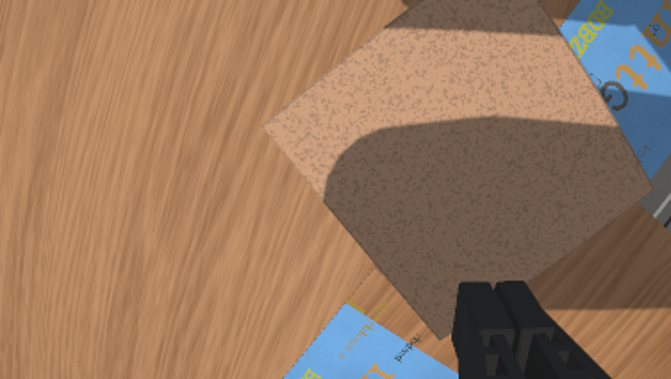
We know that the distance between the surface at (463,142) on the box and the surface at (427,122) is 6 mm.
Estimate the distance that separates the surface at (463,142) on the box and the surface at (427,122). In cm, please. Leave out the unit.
0.6
